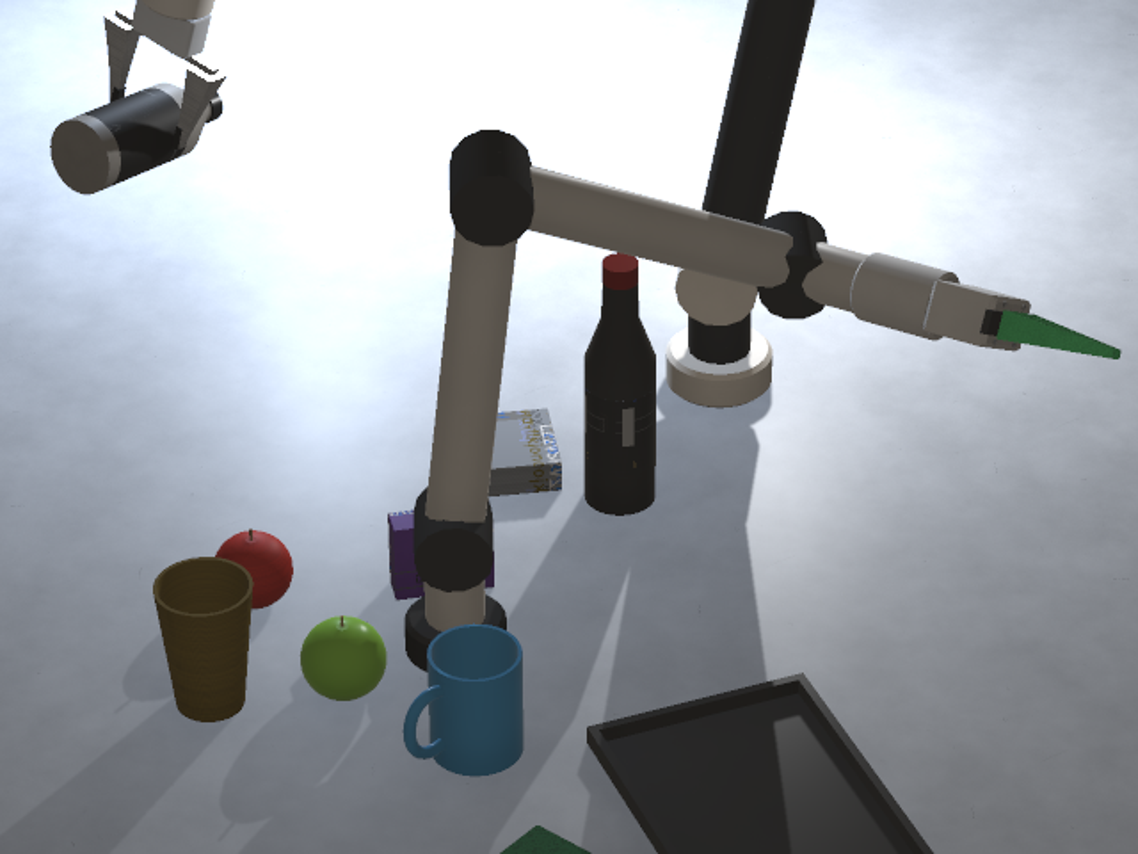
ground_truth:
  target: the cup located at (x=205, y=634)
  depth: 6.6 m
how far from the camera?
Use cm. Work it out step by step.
Depth ≈ 660.0 cm (from the question)
There's nothing to calculate: the depth is 660.0 cm.
